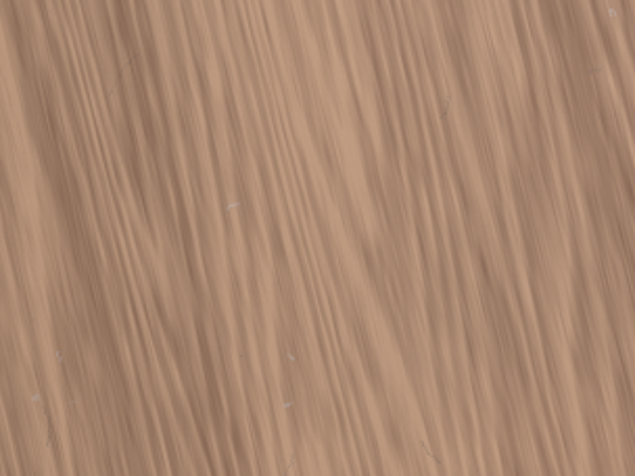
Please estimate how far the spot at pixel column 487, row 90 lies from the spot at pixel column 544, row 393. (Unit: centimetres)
Around 5.2 cm.
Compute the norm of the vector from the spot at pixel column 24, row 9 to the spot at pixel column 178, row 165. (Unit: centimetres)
roughly 4.1 cm
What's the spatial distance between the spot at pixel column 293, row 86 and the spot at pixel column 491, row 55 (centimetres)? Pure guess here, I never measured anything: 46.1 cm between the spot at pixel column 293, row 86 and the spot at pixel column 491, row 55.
Roughly 3.5 cm in a straight line.
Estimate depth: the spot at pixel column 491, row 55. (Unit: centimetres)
20.7 cm.
